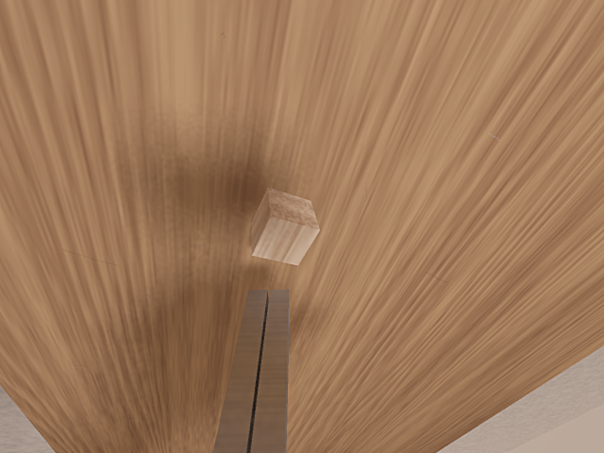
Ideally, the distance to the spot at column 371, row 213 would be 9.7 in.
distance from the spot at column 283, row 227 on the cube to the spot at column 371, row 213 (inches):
2
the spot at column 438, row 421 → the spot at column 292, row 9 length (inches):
18.3
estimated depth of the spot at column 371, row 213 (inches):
5.5
